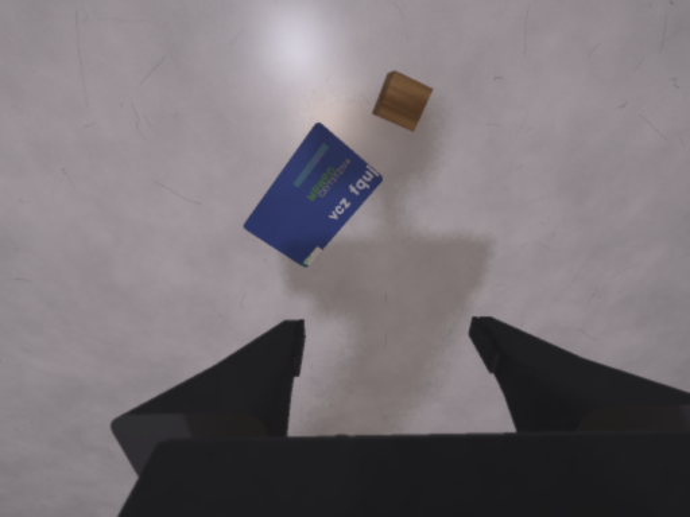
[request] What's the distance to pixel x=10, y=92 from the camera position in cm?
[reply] Looks like 16.2 cm.
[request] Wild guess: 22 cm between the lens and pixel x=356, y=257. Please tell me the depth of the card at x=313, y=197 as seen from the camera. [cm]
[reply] Roughly 19.7 cm from the viewpoint.
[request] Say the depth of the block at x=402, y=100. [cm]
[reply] About 15.3 cm.
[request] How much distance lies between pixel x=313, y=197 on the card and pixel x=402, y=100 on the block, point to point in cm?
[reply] Roughly 7.8 cm in a straight line.
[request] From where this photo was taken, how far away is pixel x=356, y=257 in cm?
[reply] Roughly 22.1 cm.
